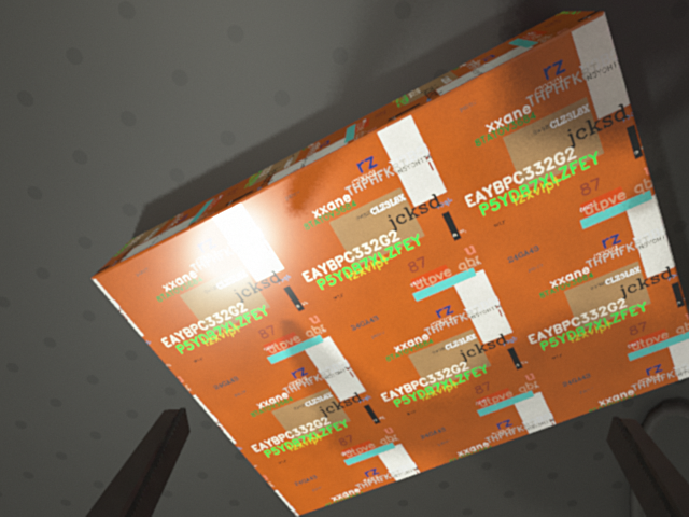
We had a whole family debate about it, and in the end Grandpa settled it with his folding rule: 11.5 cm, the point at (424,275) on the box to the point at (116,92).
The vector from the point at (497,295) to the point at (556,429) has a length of 10.2 cm.
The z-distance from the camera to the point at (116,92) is 16.6 cm.
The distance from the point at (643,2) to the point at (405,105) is 7.8 cm.
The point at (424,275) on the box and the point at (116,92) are 11.5 cm apart.
